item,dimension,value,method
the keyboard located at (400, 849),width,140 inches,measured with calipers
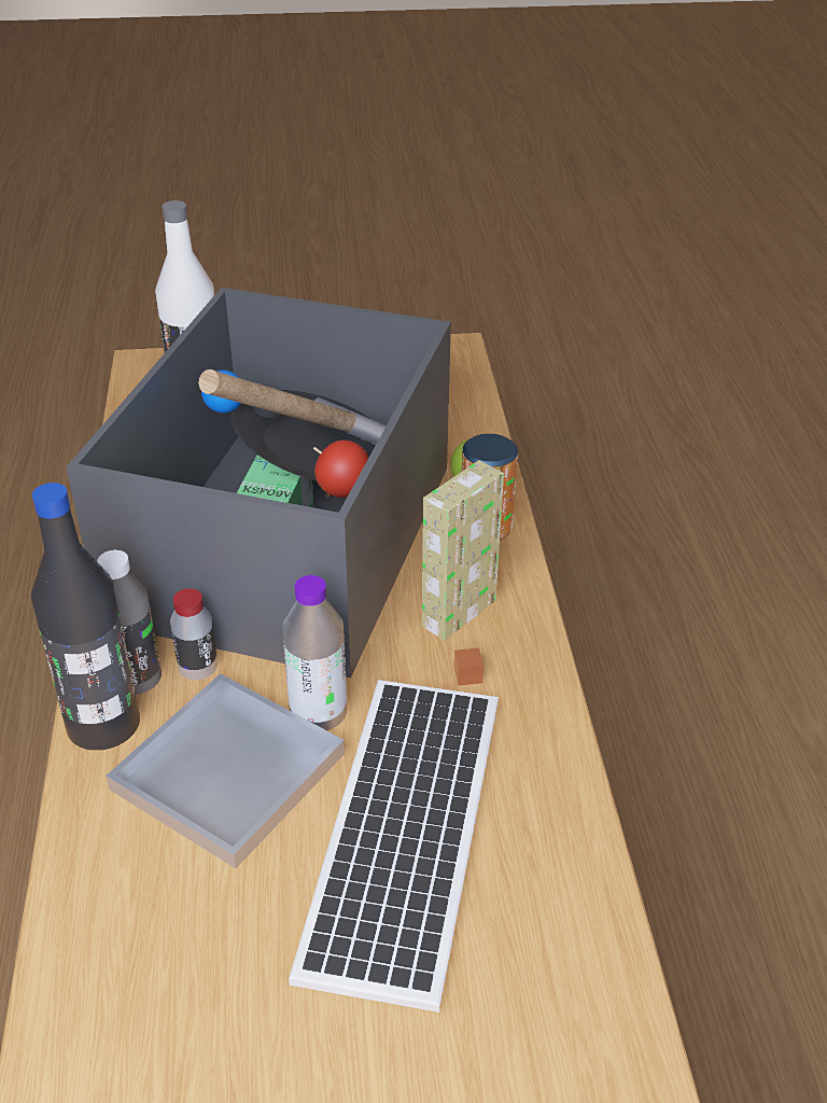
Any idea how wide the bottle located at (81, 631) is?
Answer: 2.9 inches
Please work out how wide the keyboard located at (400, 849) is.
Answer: 140 inches can't be right. It looks like about 5.2 inches.
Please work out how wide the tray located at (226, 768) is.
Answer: 6.7 inches
